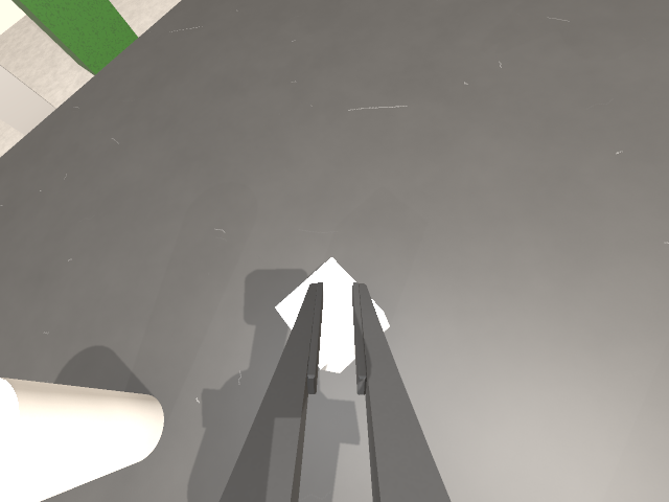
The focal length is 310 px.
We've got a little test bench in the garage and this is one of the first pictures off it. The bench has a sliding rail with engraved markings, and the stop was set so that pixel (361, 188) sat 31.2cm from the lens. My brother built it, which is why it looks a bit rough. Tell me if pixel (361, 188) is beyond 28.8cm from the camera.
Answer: Yes
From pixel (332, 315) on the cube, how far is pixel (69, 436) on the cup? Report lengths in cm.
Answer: 17.3cm
